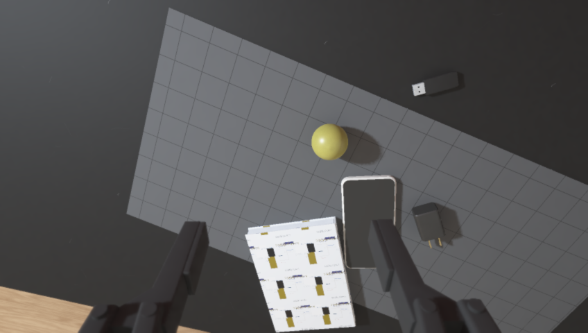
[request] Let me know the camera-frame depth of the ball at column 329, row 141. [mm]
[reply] 361mm
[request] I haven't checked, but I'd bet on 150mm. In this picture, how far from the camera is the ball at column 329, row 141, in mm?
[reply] 361mm
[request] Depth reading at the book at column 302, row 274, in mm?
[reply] 465mm
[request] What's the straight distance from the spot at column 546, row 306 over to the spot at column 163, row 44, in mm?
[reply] 623mm
